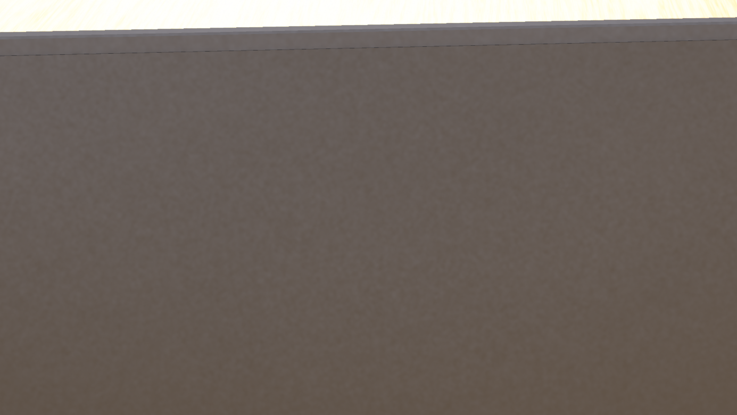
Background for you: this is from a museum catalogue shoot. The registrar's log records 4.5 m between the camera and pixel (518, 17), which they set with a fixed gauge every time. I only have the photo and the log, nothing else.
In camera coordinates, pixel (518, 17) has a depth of 4.5 m.
